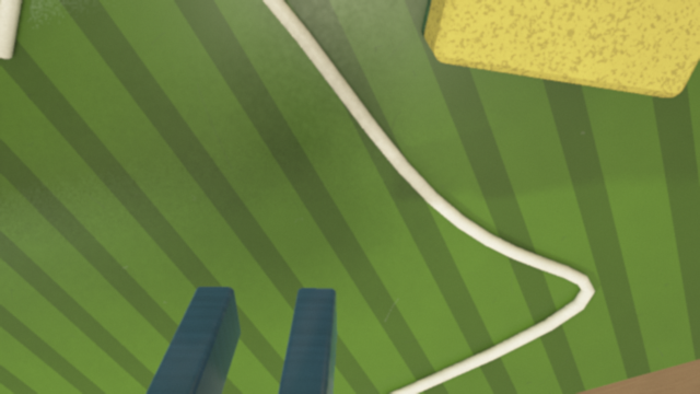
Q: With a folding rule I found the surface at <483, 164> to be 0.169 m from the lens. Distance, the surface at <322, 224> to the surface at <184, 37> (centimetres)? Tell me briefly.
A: It comes to 8.2 cm.
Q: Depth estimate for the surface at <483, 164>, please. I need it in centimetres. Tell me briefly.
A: 16.9 cm from the camera.
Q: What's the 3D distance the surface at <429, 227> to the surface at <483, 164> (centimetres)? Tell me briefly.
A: It comes to 3.3 cm.
